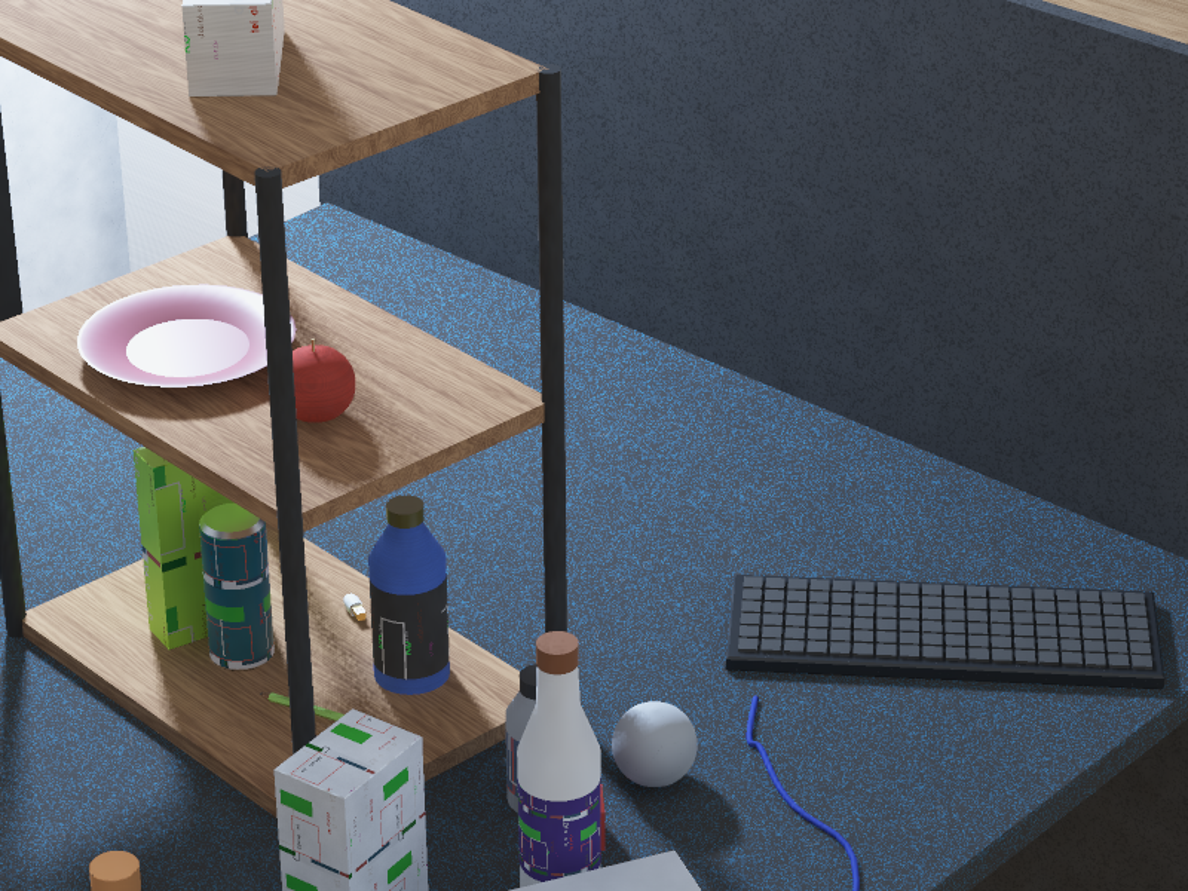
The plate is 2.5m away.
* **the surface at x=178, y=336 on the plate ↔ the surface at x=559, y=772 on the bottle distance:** 0.5m.
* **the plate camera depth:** 2.5m.
